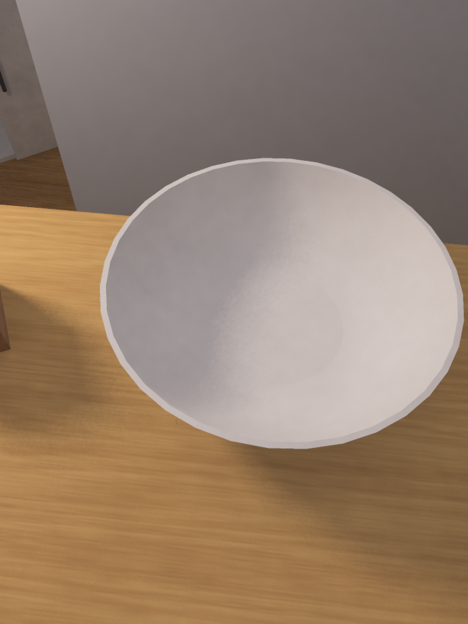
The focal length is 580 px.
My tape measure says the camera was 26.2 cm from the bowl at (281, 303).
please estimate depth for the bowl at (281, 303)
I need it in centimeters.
26.2 cm
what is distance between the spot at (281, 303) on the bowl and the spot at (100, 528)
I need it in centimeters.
11.9 cm
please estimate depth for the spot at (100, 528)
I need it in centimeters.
20.8 cm
